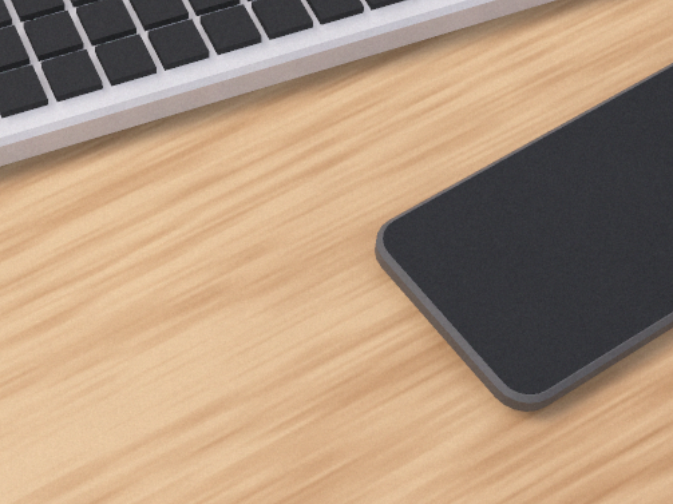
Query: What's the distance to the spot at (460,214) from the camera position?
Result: 56.1 centimetres.
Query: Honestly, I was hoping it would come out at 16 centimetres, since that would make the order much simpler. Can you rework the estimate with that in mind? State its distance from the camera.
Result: 56.1 centimetres.
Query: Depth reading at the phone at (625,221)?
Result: 56.4 centimetres.
